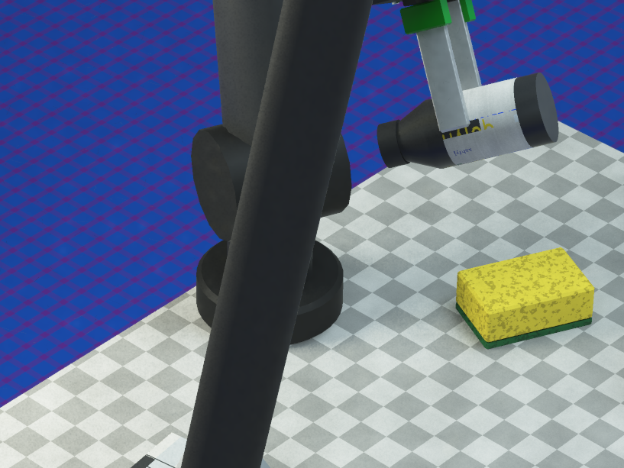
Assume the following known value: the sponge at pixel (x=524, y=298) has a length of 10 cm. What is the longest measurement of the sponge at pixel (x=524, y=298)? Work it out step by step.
Physical size = 10.0 cm (given)
No estimate is needed, so the answer is 10.0 cm.
